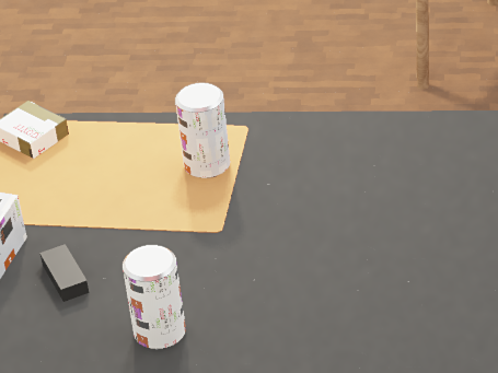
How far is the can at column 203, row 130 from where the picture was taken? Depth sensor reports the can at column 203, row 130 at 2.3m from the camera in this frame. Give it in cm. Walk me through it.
Distance ≈ 230.0 cm, as given
Answer: 230.0 cm
